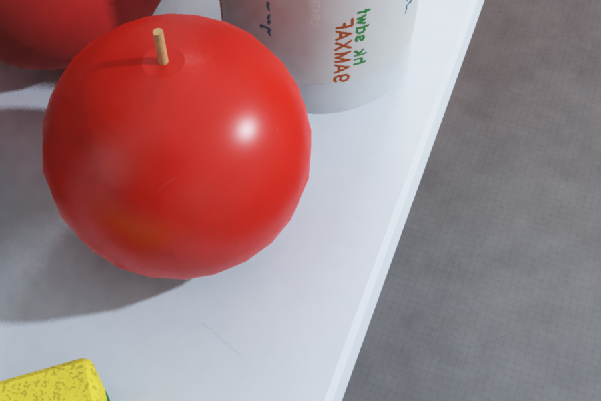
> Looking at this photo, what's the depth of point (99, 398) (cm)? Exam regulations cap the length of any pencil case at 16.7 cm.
21.6 cm
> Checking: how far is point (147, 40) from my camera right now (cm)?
22.3 cm
